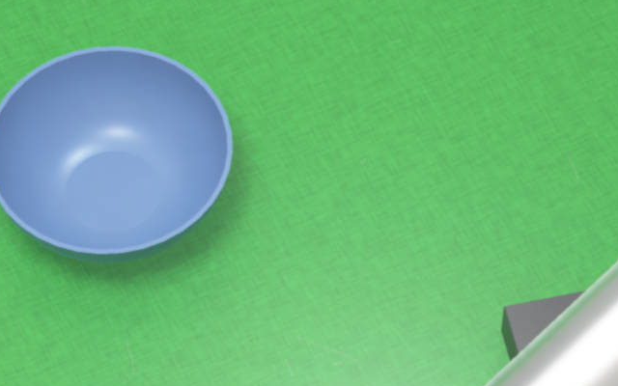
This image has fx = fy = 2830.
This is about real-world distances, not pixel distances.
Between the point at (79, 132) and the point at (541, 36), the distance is 1 ft.
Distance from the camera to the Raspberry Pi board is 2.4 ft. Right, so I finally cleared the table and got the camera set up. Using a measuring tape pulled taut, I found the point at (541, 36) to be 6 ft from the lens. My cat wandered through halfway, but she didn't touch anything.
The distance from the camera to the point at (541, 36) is 6 ft.
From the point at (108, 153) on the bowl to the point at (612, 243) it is 1 ft.
